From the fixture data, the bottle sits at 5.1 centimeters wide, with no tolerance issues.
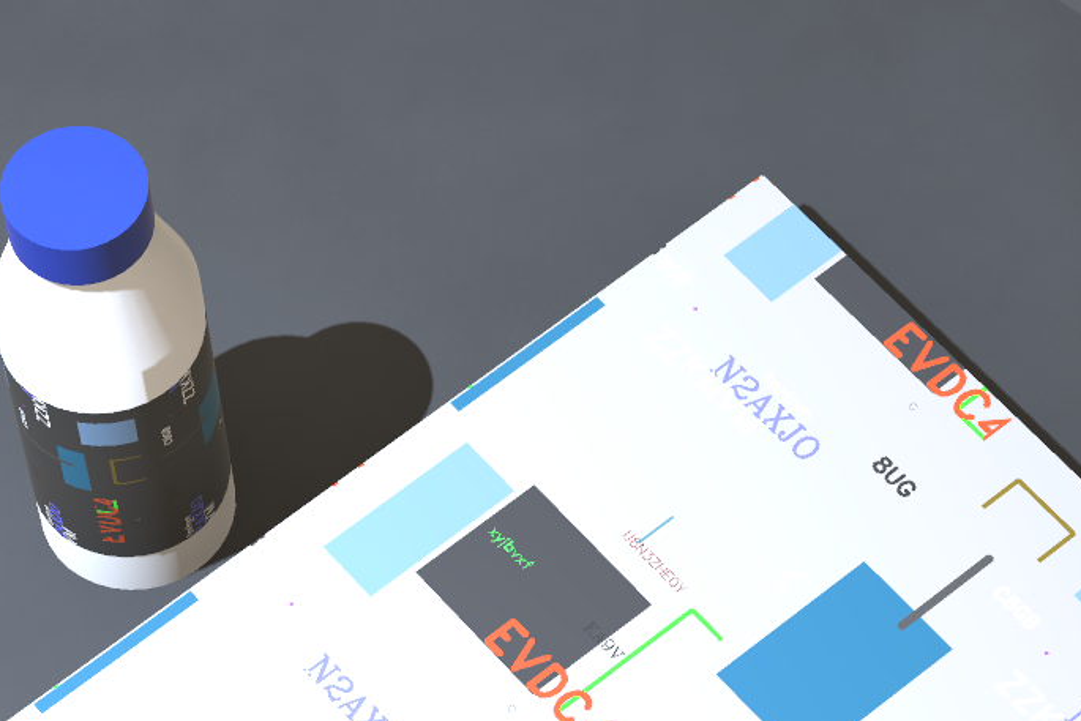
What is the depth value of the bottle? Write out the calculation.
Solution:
Physical size ≈ 5.1 cm (given)
Endpoints: (6, 380), (208, 335)
Size in the image = √((208 - 6)² + (380 - 335)²) = 207 px
Focal length ≈ 4780 px
Depth = focal length · physical size / size in the image = 4780 · 5.1 / 207 = 117.8 cm
